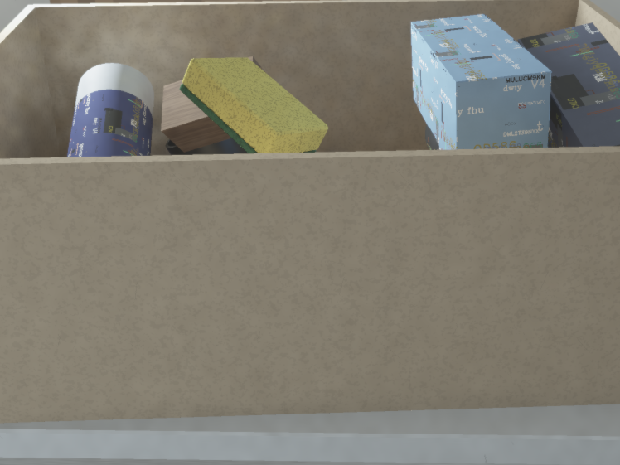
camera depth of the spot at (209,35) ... 872 millimeters.
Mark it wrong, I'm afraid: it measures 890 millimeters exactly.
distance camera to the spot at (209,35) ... 890 millimeters.
